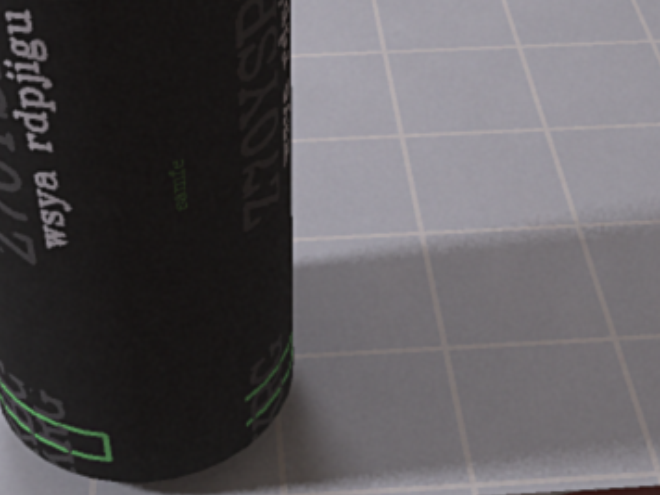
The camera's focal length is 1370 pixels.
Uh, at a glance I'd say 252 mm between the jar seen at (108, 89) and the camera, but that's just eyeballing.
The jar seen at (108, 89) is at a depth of 208 mm.
